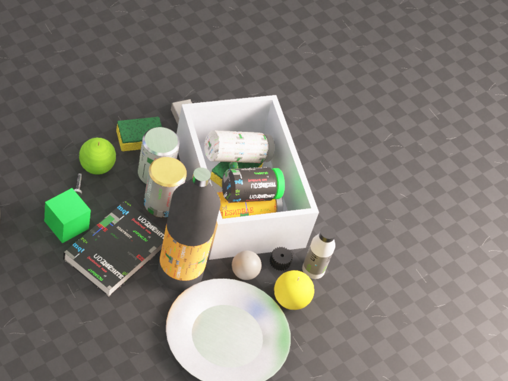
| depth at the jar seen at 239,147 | 2.28 m |
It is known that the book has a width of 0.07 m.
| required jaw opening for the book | 0.07 m |
